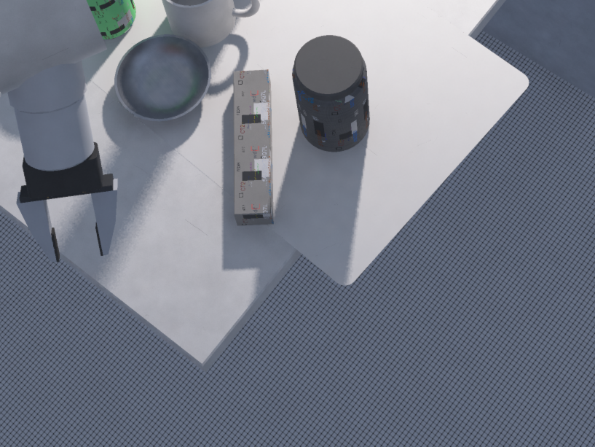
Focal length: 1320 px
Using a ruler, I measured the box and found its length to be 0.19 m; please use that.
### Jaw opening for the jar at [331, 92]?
~0.08 m.

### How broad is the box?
~0.04 m.

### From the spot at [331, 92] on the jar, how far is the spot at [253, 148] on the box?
~0.15 m.

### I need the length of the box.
0.19 m.

